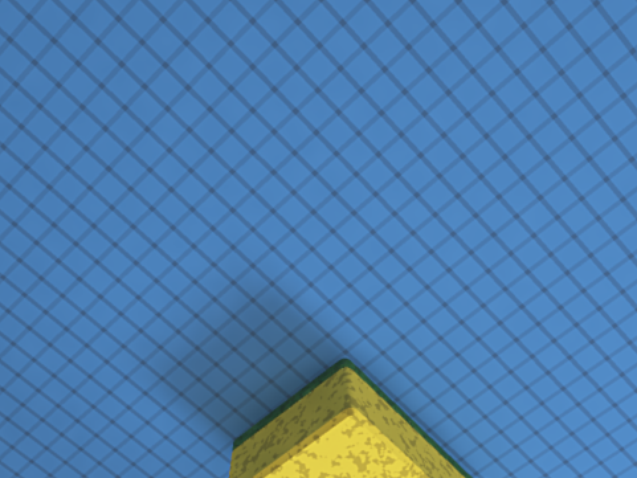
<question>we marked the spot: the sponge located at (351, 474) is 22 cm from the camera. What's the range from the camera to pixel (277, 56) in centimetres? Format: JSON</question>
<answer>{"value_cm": 19.8}</answer>
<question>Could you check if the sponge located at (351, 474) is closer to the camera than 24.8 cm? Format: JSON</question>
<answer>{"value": true}</answer>
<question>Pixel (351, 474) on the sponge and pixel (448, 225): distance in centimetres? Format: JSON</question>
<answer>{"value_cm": 8.5}</answer>
